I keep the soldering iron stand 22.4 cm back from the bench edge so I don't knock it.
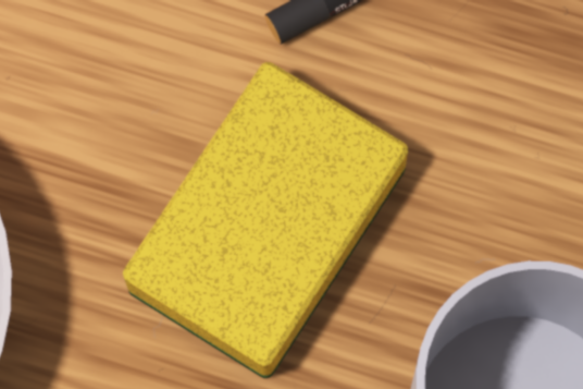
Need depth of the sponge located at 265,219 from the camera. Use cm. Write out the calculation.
Real size ≈ 7.1 cm
Edge pixels: (191, 169), (342, 267)
Size in pixels = √((342 - 191)² + (267 - 169)²) = 180 px
Focal length ≈ 2290 px
Depth = focal length × real size / size in pixels = 2290 × 7.1 / 180 = 90.3 cm
